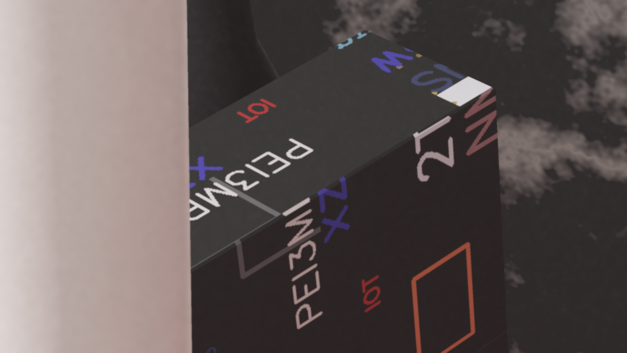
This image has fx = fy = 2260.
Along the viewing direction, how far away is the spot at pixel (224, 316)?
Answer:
65.9 cm
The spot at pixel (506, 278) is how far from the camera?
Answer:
132.8 cm
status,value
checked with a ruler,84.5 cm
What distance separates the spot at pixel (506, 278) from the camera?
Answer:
84.5 cm
